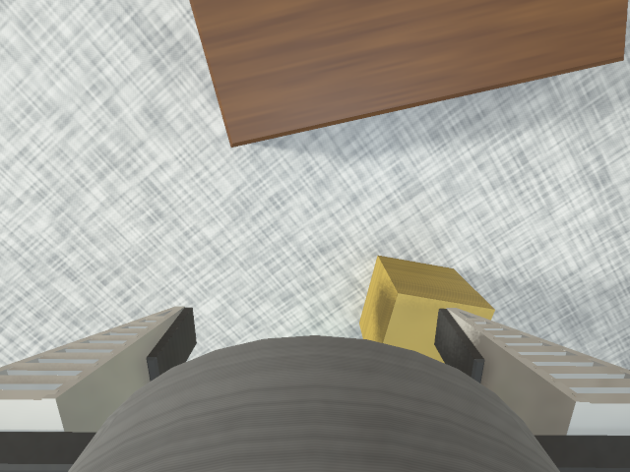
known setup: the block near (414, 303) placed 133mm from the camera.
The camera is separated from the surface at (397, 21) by 108mm.
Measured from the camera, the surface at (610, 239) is 170mm away.
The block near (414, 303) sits 133mm from the camera.
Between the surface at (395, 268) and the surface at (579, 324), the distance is 119mm.
